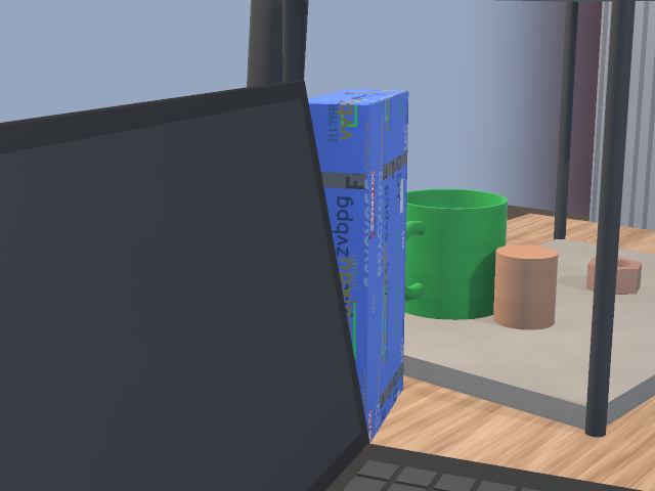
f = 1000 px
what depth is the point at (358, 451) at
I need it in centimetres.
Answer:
50.1 centimetres
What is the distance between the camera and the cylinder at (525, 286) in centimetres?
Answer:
68.4 centimetres
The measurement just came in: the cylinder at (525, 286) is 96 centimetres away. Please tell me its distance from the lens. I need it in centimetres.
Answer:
96 centimetres
